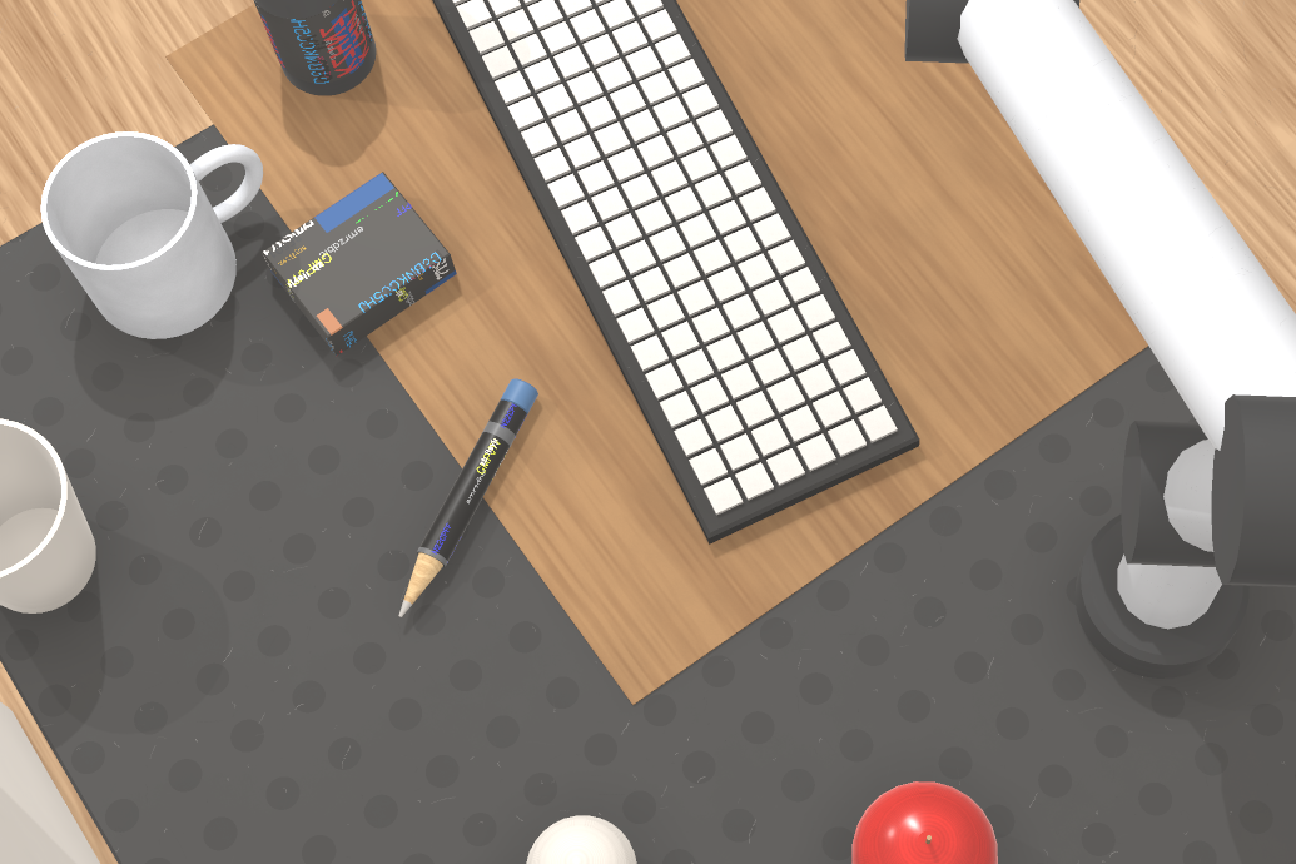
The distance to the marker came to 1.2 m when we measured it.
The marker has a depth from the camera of 1.2 m.
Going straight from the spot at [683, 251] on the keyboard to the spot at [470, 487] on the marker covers 0.2 m.
